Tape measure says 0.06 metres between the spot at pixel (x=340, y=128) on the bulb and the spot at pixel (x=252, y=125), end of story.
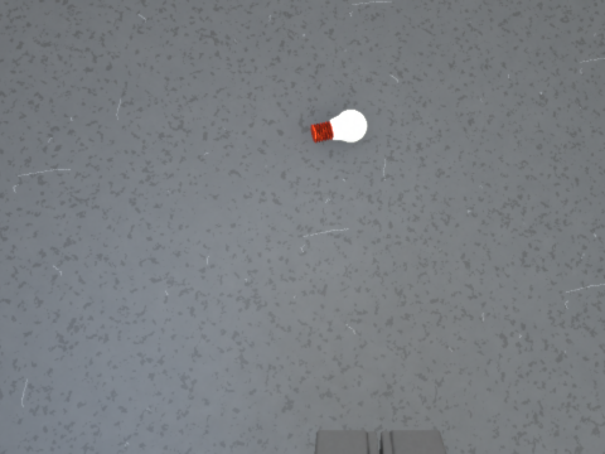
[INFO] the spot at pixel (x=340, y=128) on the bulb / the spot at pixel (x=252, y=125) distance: 0.06 metres
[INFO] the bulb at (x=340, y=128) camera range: 0.34 metres
